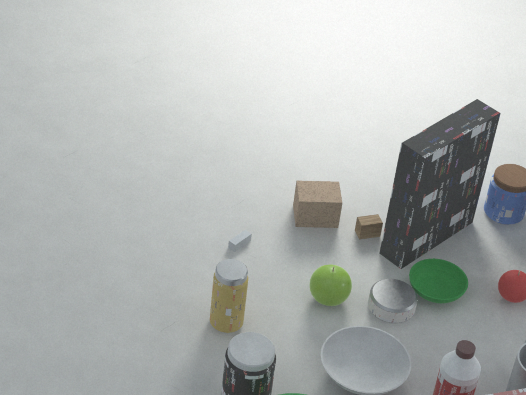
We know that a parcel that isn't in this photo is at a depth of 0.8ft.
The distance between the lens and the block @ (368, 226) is 8.4ft.
